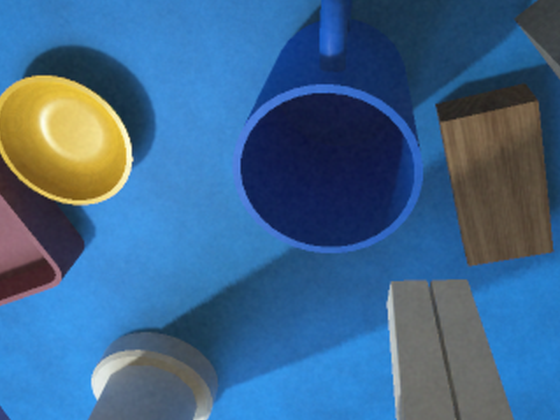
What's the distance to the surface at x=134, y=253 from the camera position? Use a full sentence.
The camera sees the surface at x=134, y=253 at a depth of 36.9 cm.
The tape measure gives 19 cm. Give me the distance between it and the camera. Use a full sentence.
Measured from the camera, the surface at x=134, y=253 is 19 cm away.
